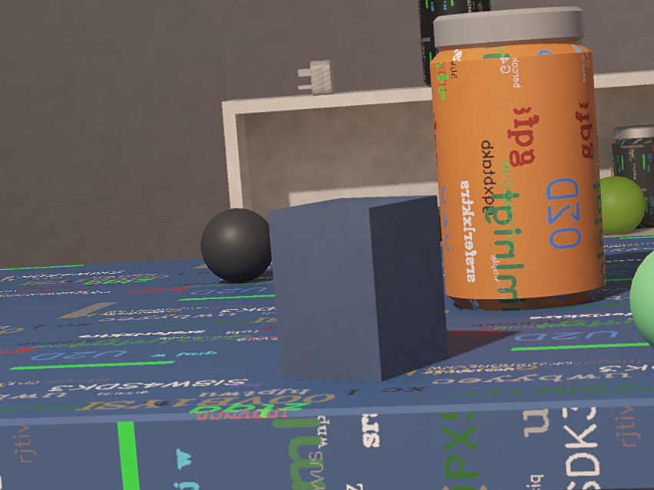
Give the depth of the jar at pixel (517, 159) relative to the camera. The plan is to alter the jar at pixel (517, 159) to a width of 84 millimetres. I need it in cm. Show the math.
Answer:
True size: about 7.0 cm
Endpoints: (437, 165), (598, 154)
Size in pixels = sqrt((598 - 437)^2 + (165 - 154)^2) = 161 px
Focal length: about 1850 px
Distance from the camera = focal length * true size / size in pixels = 1850 * 7.0 / 161 = 80.4 cm
